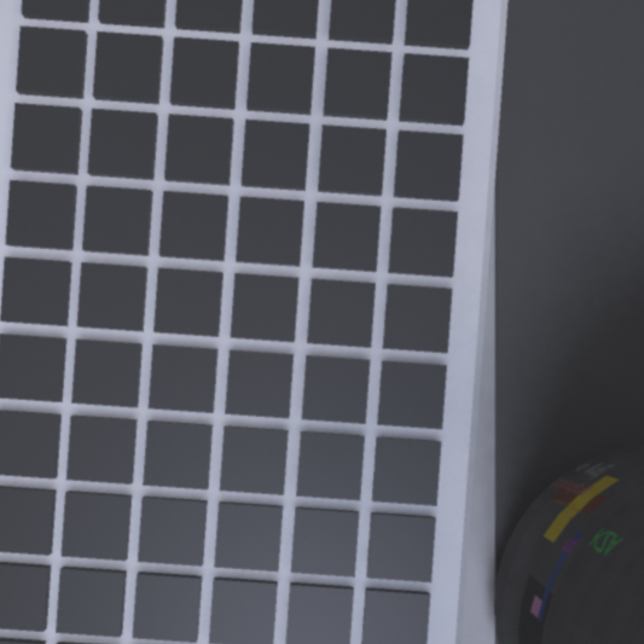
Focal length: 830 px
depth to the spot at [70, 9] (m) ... 0.21
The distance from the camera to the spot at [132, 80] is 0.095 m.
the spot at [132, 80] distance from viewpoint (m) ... 0.095
